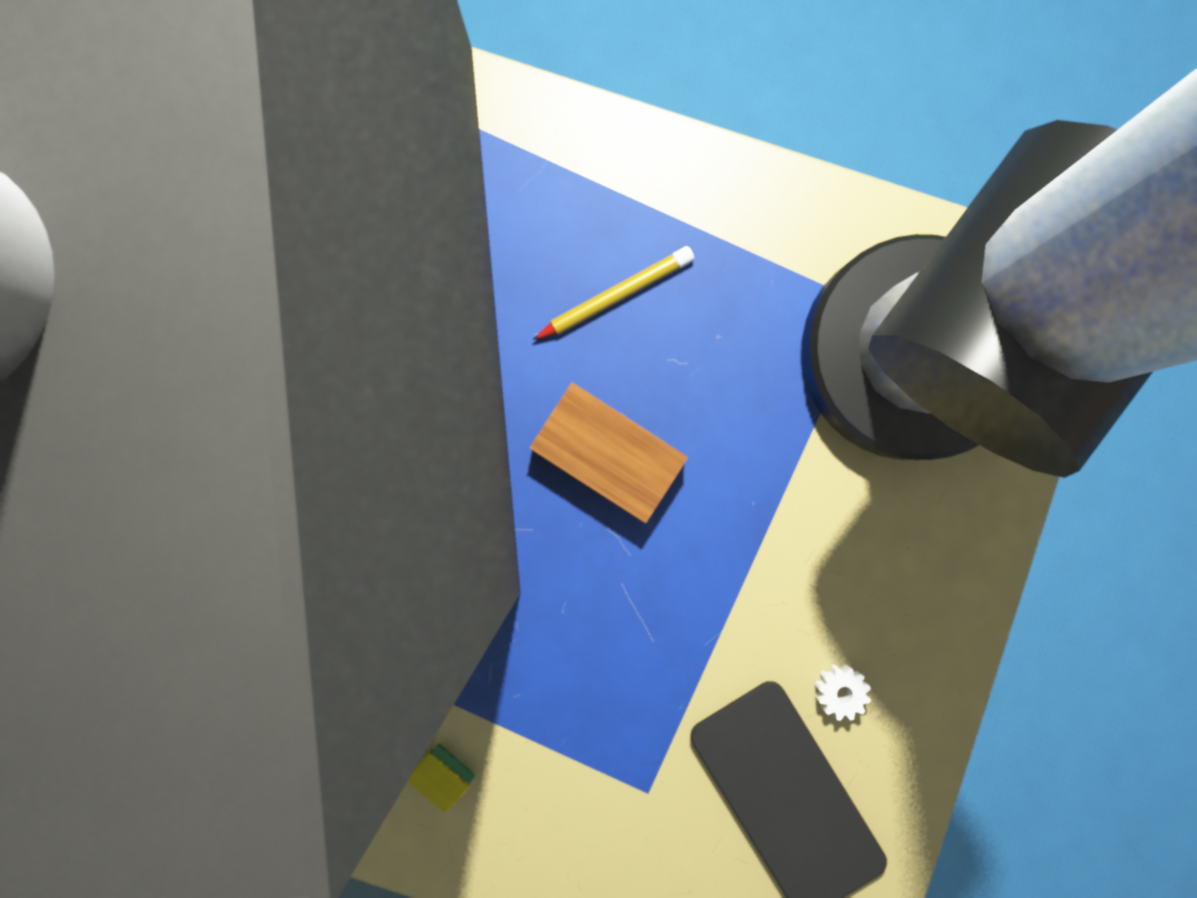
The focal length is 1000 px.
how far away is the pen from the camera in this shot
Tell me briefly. Approximately 0.64 m.
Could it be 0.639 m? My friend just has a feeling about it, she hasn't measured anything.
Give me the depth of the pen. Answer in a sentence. That's 0.64 m.
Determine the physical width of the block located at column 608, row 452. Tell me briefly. Around 0.049 m across.
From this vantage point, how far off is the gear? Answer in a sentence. The depth is 0.636 m.
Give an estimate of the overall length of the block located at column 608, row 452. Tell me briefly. Maybe 0.086 m.
